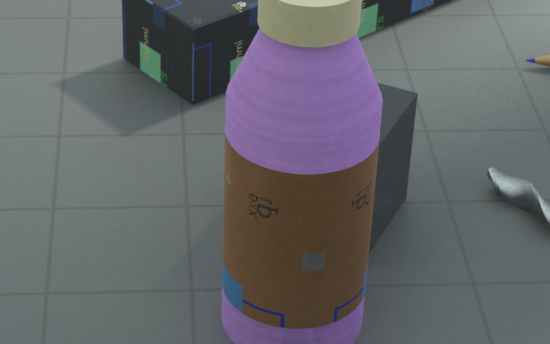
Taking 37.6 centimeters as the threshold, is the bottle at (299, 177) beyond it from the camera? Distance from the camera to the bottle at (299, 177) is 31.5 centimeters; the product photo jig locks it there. no
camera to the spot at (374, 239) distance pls 38.5 centimeters
